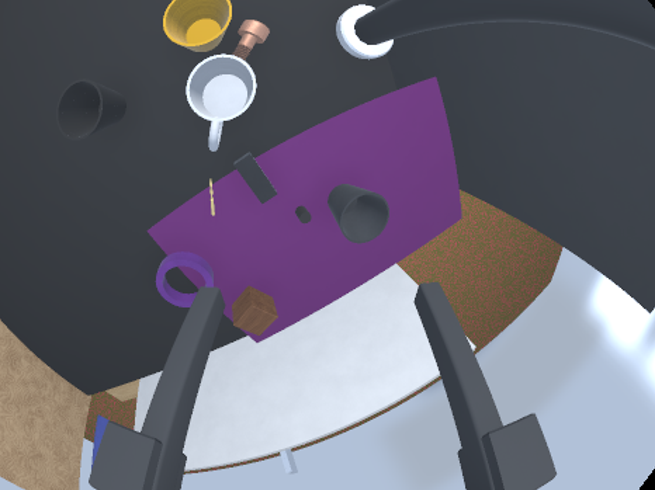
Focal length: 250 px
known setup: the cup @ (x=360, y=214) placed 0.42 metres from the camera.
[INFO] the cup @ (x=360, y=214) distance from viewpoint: 0.42 metres
